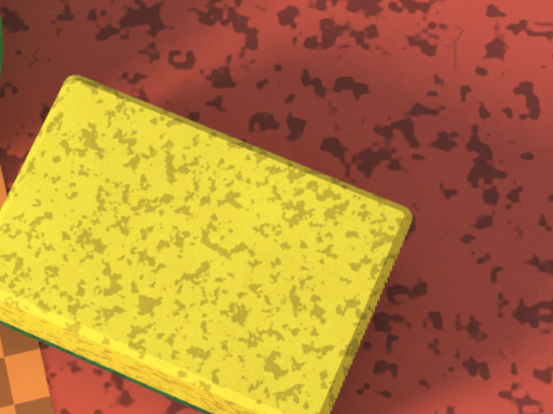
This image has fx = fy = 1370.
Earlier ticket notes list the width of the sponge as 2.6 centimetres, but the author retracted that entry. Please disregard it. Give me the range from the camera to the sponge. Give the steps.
True size ≈ 8.7 cm
Edges: (12, 185), (362, 335)
Size in pixels = √((362 − 12)² + (335 − 185)²) = 381 px
Depth = focal length × true size / size in pixels = 1370 × 8.7 / 381 = 31.3 cm
